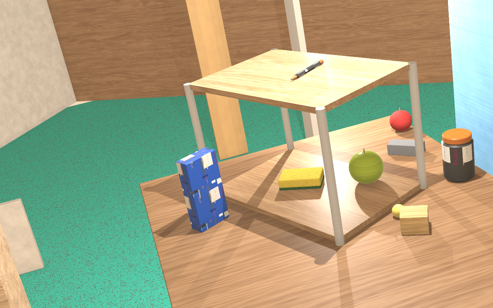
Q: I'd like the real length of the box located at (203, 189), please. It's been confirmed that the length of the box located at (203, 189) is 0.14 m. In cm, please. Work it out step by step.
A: Real size ≈ 14.0 cm (your figure)
Answer: 14.0 cm
